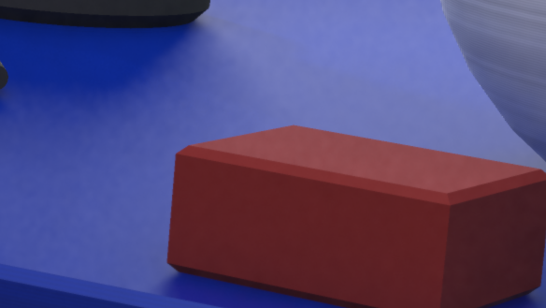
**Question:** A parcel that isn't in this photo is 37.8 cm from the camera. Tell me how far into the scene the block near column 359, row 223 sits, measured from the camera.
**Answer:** 44.3 cm.

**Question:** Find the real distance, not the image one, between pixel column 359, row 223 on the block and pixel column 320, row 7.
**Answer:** They're about 40.4 cm apart.

